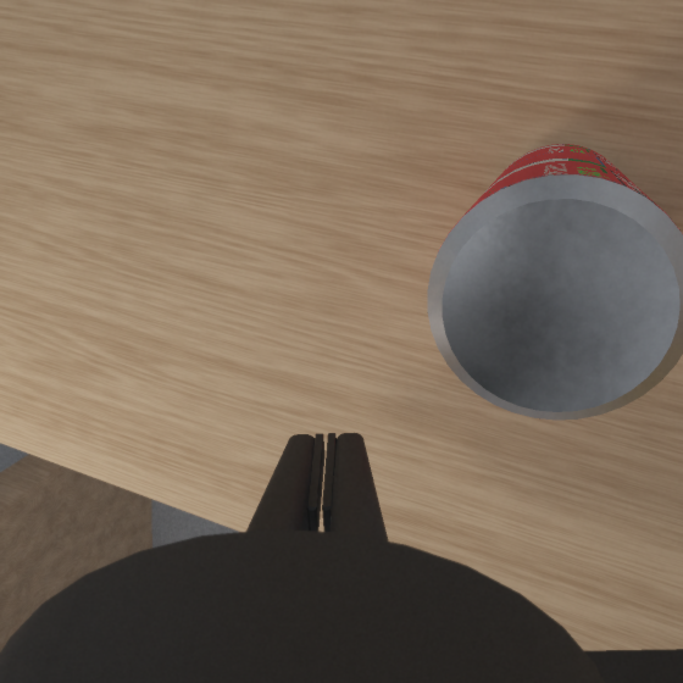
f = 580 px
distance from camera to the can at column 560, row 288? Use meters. 0.115
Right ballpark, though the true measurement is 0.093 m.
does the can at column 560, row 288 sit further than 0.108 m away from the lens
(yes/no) no
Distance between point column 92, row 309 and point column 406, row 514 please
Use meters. 0.172
